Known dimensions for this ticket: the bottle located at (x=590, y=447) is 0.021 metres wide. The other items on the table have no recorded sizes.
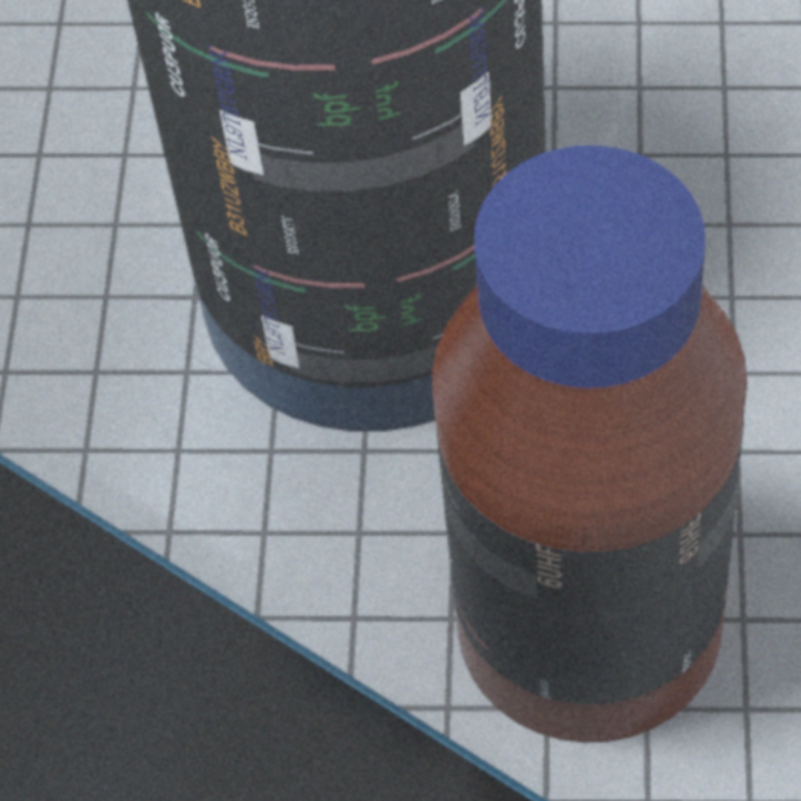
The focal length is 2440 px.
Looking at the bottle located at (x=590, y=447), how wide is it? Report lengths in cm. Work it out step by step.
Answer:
Real span = 2.1 cm (as stated)
Answer: 2.1 cm
